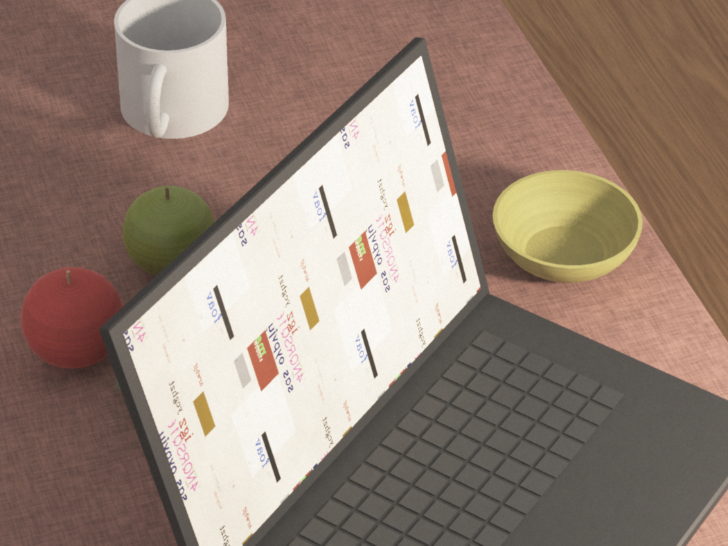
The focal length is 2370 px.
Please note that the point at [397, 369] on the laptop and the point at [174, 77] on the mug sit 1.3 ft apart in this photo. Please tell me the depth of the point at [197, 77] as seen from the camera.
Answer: 7.2 ft
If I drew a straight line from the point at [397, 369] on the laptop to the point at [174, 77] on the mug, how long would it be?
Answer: 1.3 ft
